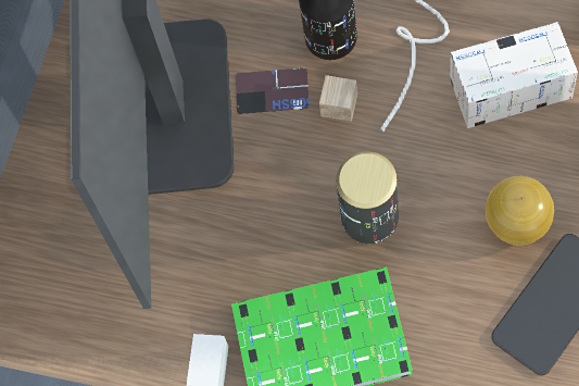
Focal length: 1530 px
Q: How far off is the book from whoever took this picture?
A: 1.68 meters
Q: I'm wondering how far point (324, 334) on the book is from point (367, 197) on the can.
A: 0.17 meters
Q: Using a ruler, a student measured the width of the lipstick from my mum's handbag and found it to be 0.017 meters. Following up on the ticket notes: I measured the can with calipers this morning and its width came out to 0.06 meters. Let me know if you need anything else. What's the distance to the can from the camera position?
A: 1.56 meters
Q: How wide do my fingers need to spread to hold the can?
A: 0.06 meters
